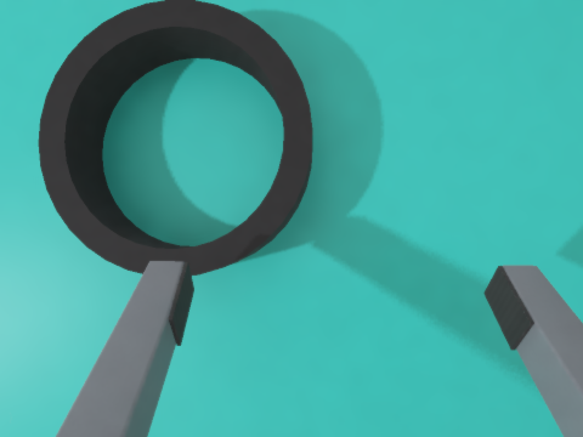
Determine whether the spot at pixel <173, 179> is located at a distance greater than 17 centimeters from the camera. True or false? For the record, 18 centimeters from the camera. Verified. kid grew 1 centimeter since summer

True

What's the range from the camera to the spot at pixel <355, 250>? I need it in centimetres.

17 centimeters

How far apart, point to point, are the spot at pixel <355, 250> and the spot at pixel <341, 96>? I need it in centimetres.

7 centimeters

